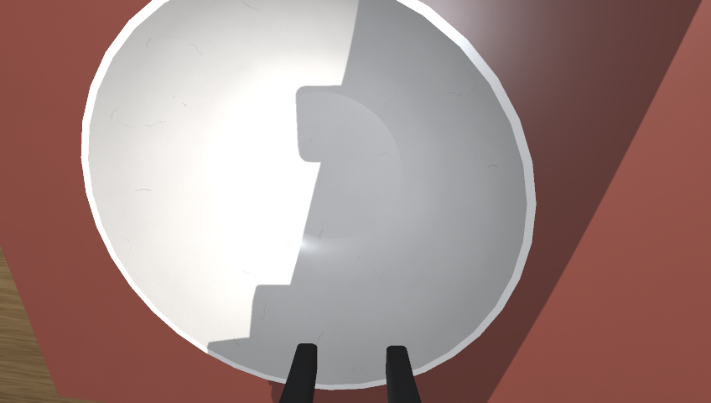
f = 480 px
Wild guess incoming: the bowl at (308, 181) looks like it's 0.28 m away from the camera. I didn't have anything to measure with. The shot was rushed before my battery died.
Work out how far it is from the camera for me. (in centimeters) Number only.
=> 23.2
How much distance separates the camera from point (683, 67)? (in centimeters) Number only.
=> 18.7
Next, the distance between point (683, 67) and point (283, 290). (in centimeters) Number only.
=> 20.1
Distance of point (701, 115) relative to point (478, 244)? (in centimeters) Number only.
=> 10.4
